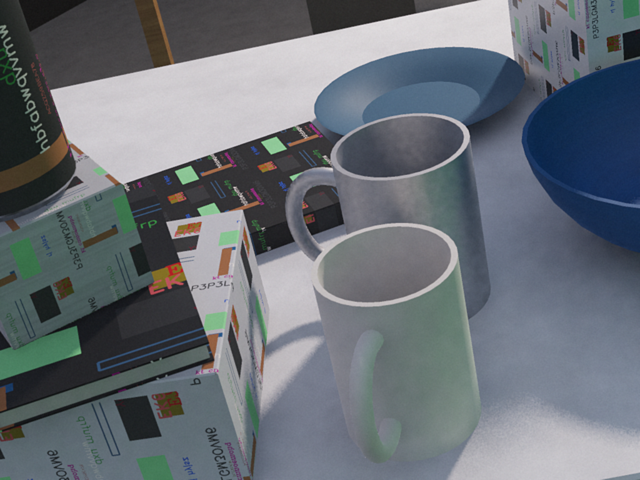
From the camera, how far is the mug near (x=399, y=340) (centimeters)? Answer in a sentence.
That's 48cm.
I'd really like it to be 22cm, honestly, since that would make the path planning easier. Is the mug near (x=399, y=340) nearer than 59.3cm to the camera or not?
yes
